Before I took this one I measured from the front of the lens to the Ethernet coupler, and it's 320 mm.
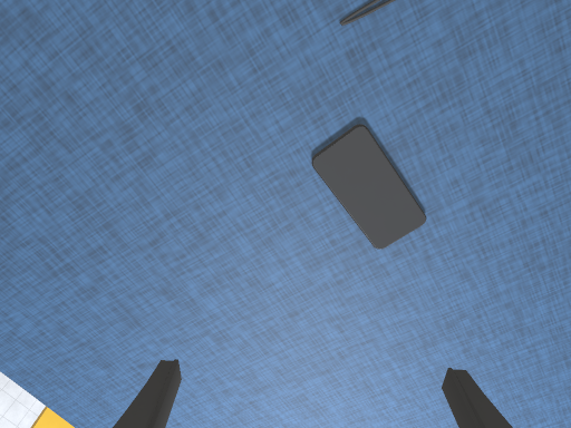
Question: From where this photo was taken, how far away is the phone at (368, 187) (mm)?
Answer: About 401 mm

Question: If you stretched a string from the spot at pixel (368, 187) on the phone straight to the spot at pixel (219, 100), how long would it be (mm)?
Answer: About 196 mm

